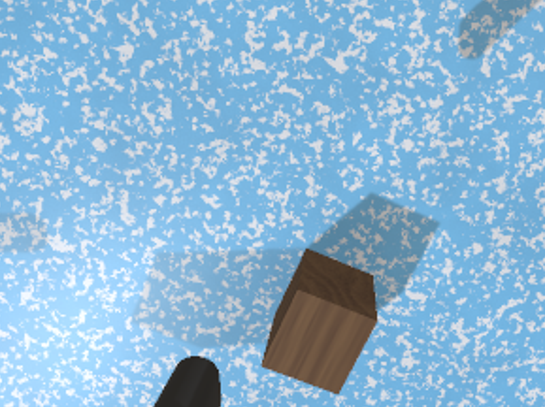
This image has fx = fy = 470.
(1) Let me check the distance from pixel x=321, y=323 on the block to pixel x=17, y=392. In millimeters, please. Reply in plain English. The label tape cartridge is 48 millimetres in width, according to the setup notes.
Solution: The Euclidean distance from pixel x=321, y=323 on the block to pixel x=17, y=392 measures 182 millimetres.
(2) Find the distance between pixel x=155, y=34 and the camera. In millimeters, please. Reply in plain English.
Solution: The z-distance from the camera to pixel x=155, y=34 is 216 millimetres.
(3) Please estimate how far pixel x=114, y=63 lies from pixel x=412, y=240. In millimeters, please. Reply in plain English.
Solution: A string stretched from pixel x=114, y=63 to pixel x=412, y=240 would measure 161 millimetres.
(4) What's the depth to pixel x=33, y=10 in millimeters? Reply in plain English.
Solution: Along the camera's viewing axis, pixel x=33, y=10 is 221 millimetres out.
